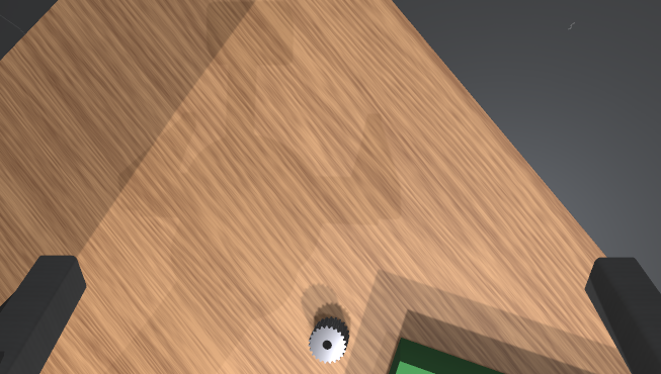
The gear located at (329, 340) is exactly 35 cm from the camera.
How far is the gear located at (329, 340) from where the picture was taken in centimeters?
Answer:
35 cm
